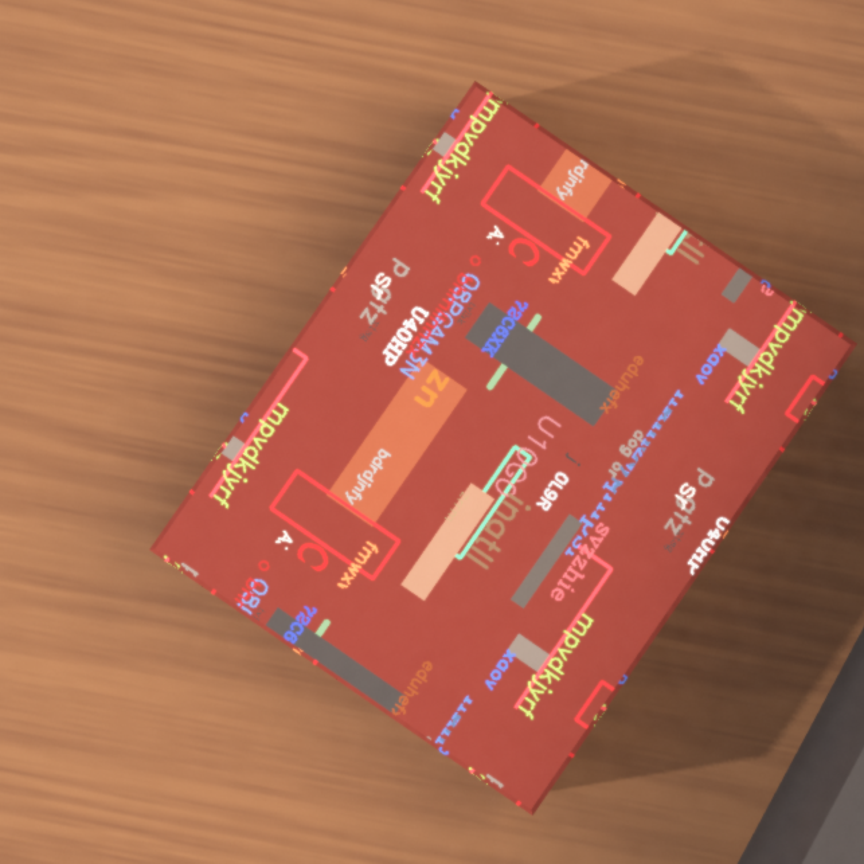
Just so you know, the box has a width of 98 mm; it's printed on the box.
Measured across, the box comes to 98 mm.
